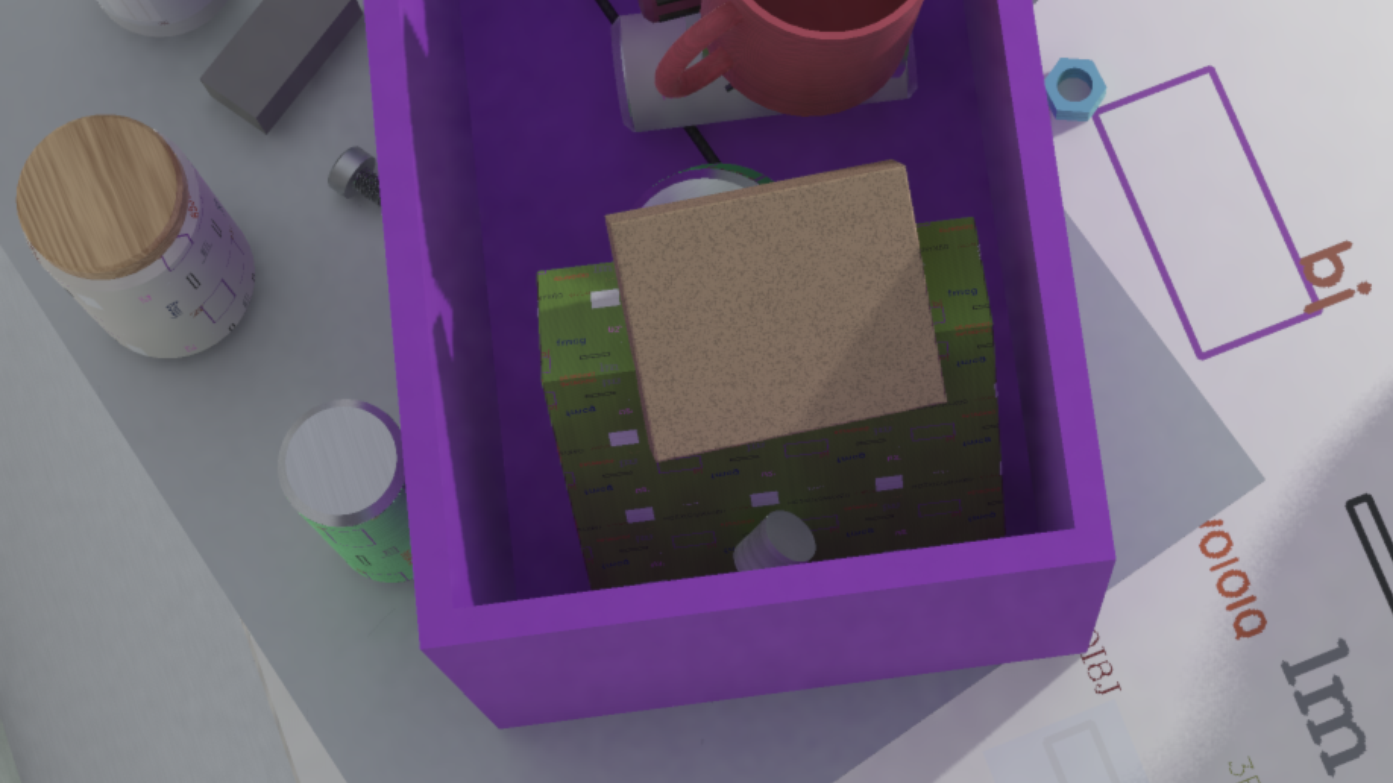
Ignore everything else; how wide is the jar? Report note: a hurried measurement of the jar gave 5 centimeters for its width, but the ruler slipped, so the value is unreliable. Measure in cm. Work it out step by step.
Distance: about 129.5 cm
Endpoints: (73, 297), (199, 174)
Size in the image = sqrt((199 - 73)^2 + (297 - 174)^2) = 176 px
Focal length: about 3100 px
Actual size = distance * size in the image / focal length = 129.5 * 176 / 3100 = 7.4 cm
